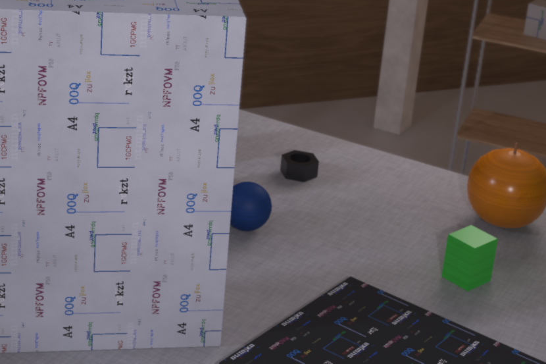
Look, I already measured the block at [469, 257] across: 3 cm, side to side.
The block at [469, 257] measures 3 cm across.
